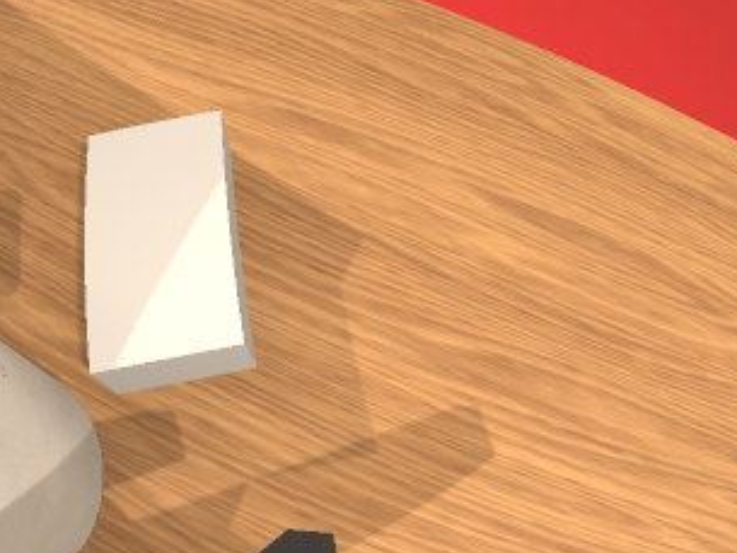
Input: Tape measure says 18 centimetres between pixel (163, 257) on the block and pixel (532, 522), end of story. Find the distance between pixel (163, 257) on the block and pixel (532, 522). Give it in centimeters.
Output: 18 cm
